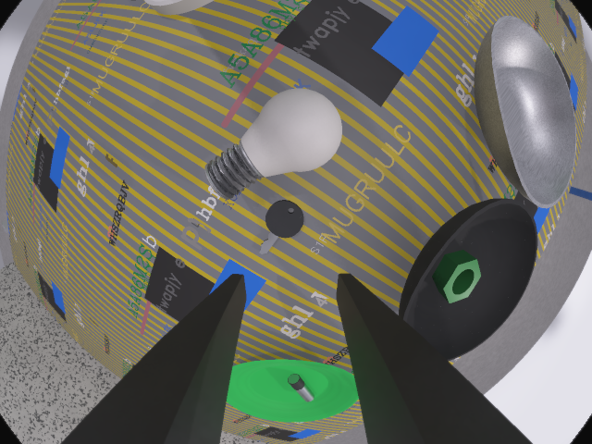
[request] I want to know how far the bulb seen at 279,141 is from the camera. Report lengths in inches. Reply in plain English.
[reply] The depth is 3.8 in.
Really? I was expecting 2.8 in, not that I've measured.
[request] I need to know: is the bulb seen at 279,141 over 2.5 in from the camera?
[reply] Yes.
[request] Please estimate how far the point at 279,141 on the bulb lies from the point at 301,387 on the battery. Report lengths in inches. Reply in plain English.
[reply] That's roughly 9.2 in.
